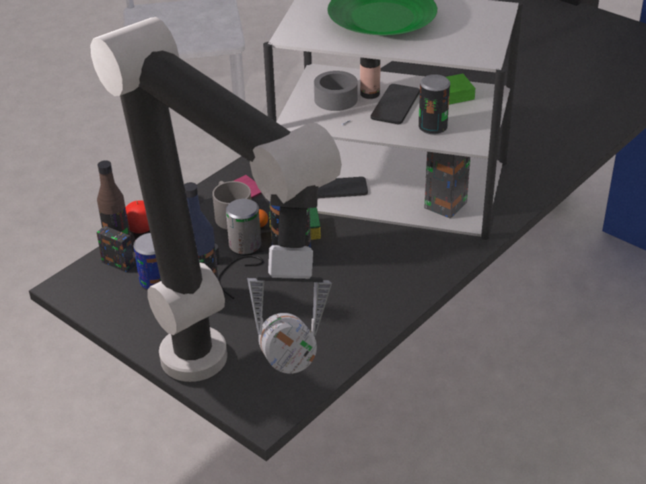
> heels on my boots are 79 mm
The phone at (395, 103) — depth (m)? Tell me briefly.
Roughly 2.57 m.
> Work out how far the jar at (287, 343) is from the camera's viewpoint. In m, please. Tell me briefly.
Maybe 1.8 m.
